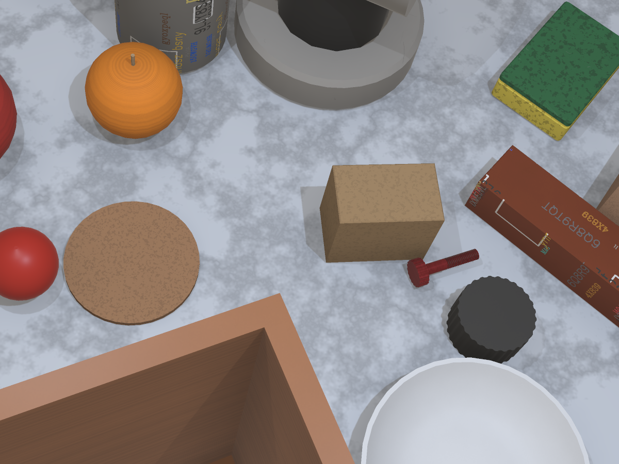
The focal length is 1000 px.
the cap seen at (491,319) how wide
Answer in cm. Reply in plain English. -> Edge to edge, the cap seen at (491,319) spans 5.1 cm.
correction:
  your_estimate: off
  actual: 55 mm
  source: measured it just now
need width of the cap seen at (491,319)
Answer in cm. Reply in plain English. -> The cap seen at (491,319) has a width of 5.5 cm.
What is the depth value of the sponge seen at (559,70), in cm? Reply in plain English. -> Relative to the camera, the sponge seen at (559,70) sits at a depth of 79.7 cm.
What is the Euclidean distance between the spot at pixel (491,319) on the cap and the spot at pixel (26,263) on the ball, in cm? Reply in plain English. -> The Euclidean distance from the spot at pixel (491,319) on the cap to the spot at pixel (26,263) on the ball measures 31.5 cm.
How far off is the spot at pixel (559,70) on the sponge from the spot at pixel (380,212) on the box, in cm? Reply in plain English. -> Going straight from the spot at pixel (380,212) on the box to the spot at pixel (559,70) on the sponge covers 22.6 cm.
